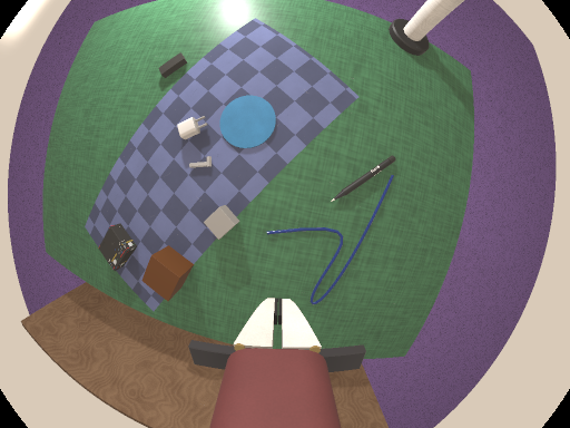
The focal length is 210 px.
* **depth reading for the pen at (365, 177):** 29.5 cm
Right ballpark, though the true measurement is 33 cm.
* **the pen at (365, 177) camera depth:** 33 cm
